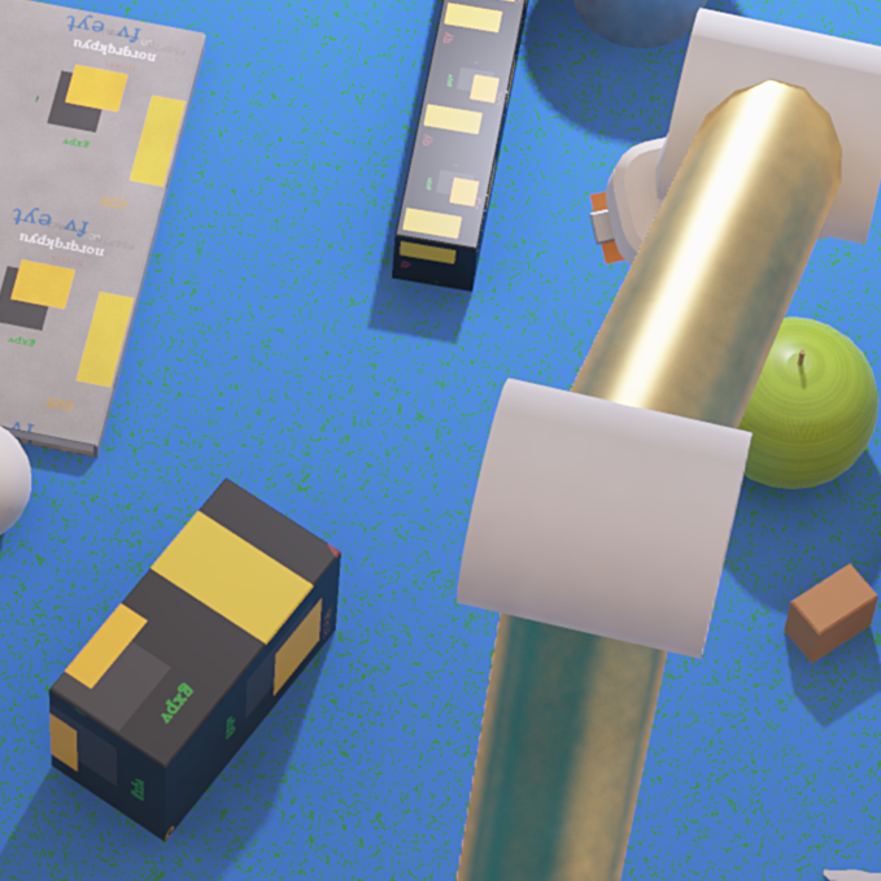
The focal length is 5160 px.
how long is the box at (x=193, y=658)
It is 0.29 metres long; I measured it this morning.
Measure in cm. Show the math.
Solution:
Real size ≈ 29.0 cm (your figure)
Answer: 29.0 cm
